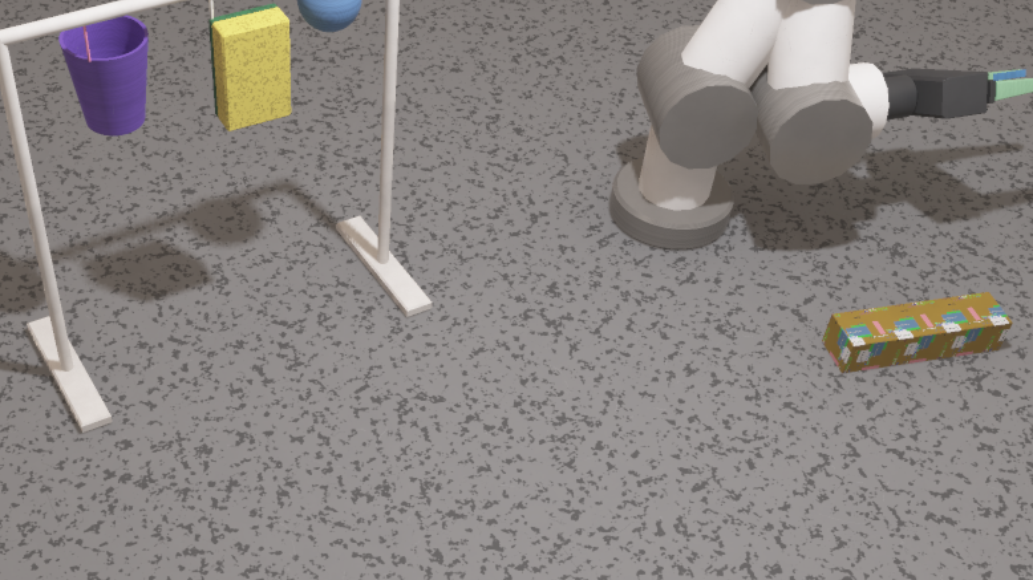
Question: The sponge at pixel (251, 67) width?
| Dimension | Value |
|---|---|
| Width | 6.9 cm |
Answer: 6.9 cm

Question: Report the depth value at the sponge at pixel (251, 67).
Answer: about 114.9 cm

